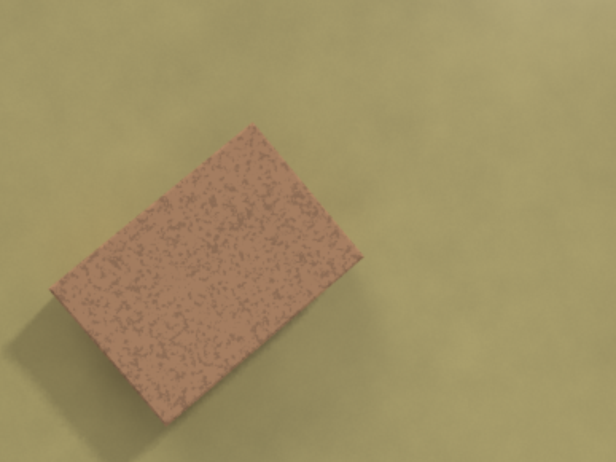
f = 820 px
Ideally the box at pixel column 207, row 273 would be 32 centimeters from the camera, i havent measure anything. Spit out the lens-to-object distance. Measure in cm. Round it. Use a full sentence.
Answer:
The scene depth at the box at pixel column 207, row 273 is 25 centimeters.
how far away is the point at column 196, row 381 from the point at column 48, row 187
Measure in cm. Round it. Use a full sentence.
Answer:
As the crow flies, the point at column 48, row 187 to the point at column 196, row 381 is 8 centimeters.
